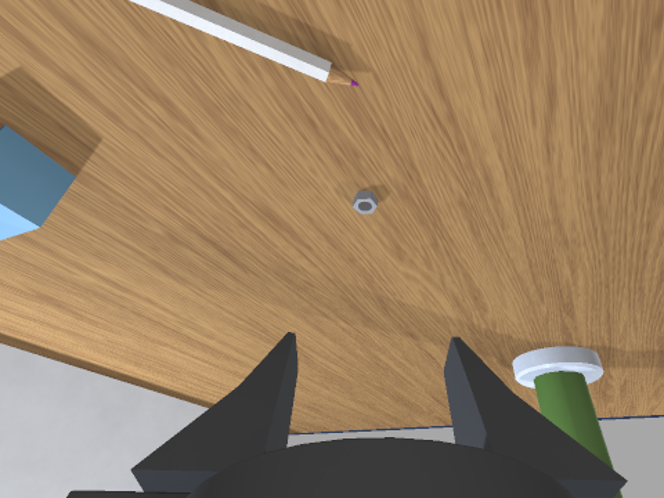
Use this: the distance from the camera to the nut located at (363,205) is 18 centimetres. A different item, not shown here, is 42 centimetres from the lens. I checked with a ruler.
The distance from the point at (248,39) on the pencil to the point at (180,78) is 4 centimetres.
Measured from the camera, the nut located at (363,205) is 18 centimetres away.
